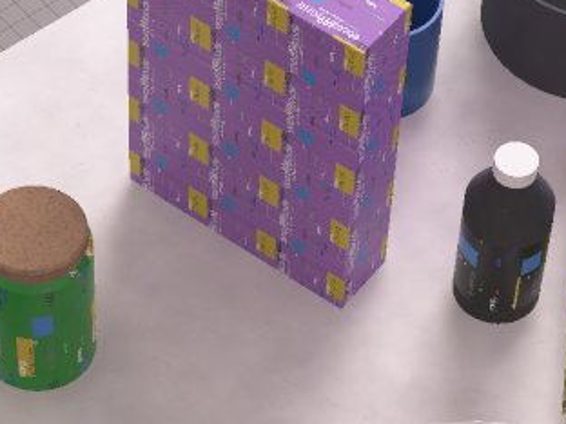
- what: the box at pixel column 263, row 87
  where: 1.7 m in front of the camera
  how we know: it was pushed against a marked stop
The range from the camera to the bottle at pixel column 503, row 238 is 1.7 m.
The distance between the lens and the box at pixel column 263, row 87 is 1.7 m.
